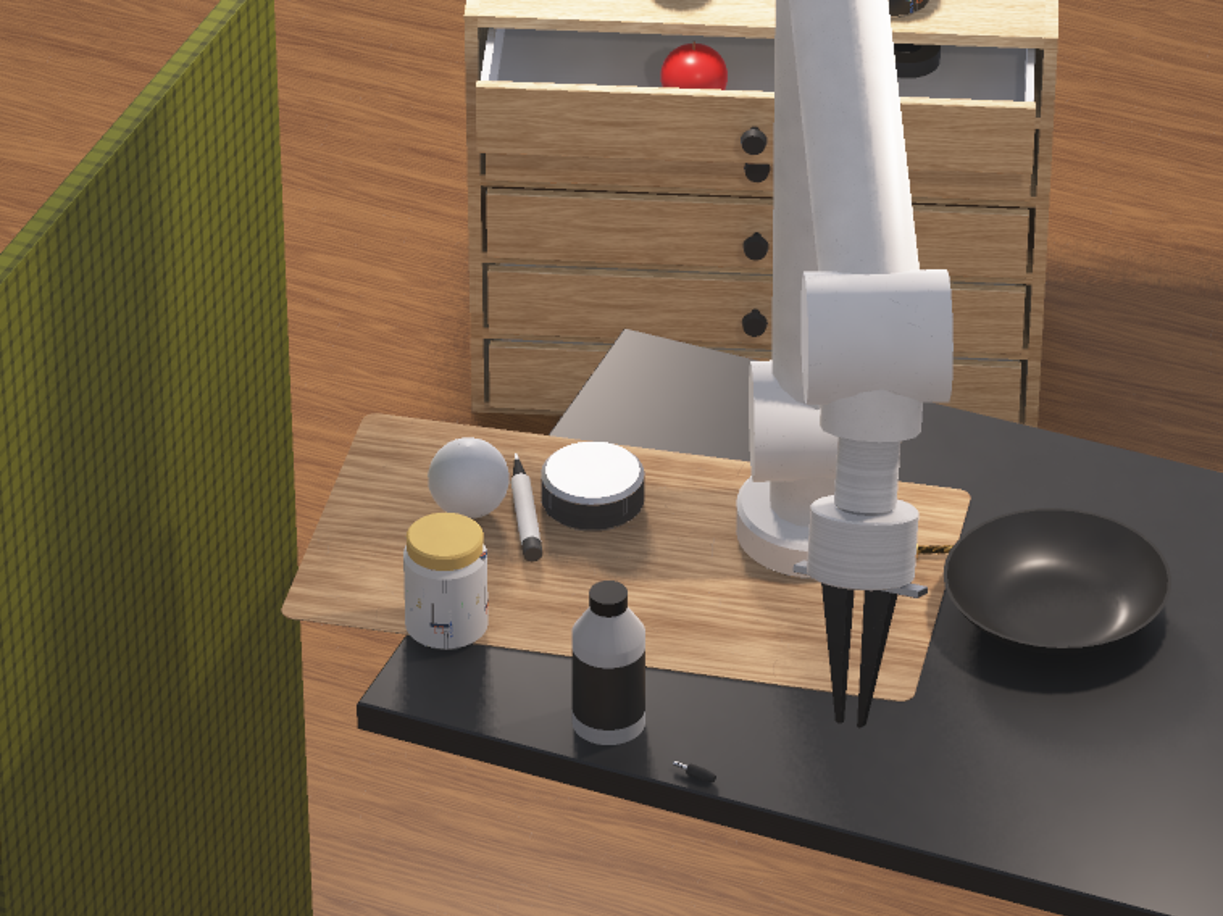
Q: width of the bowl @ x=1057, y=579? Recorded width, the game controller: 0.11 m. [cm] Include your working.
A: Distance ≈ 484.0 cm
Edge pixels: (944, 581), (1170, 581)
Size in pixels = 1170 − 944 = 226 px
Focal length ≈ 6000 px
True size = distance × size in pixels / focal length = 484.0 × 226 / 6000 = 18.2 cm
